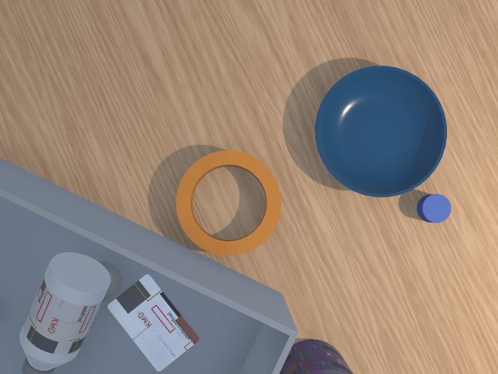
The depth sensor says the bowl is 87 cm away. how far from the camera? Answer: 87 cm
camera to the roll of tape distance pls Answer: approx. 84.1 cm
